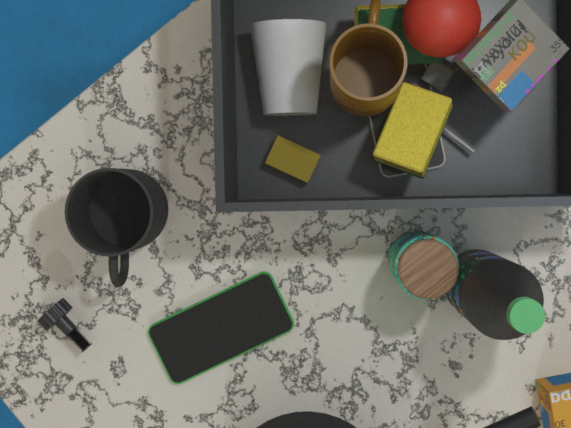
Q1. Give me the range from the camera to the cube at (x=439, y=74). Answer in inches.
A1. 45.6

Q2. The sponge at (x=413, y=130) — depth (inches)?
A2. 43.4

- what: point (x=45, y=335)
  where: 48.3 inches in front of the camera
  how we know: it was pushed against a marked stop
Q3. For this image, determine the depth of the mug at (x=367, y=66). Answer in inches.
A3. 43.9

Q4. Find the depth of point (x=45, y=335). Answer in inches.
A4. 48.3

